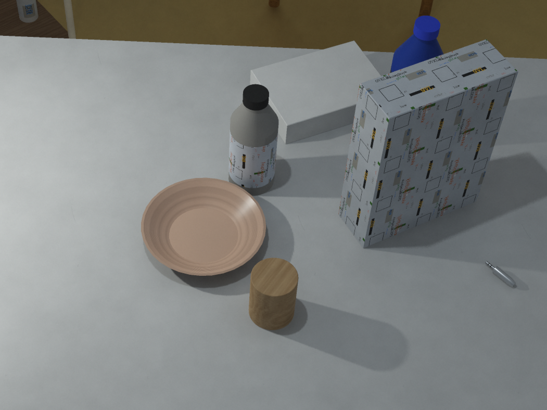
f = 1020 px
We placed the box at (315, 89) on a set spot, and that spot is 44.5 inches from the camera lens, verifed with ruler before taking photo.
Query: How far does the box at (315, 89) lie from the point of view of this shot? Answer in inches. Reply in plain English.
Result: That's given as 44.5 inches.
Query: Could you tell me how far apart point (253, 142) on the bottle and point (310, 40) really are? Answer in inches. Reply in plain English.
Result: I get 45.6 inches.
